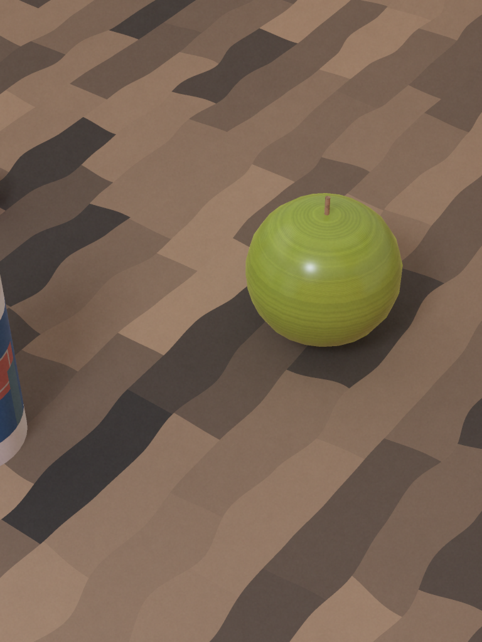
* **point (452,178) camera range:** 29.5 in
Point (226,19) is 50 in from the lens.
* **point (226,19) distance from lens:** 50 in
